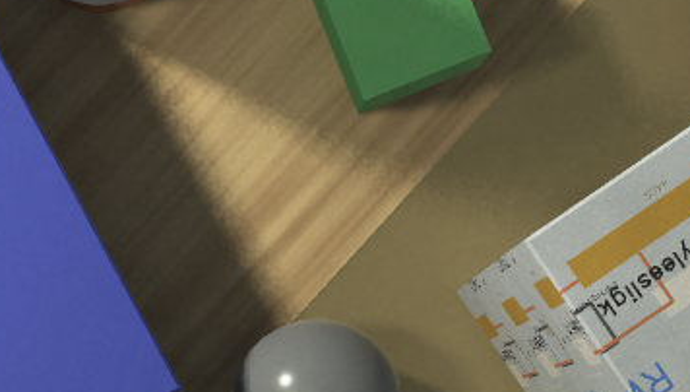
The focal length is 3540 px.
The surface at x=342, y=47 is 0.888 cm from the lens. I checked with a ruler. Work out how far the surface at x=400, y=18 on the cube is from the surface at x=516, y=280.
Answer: They're about 0.127 metres apart.
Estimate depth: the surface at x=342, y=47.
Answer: I think there's been a mix-up: it looks like 0.888 metres, not 0.888 cm.
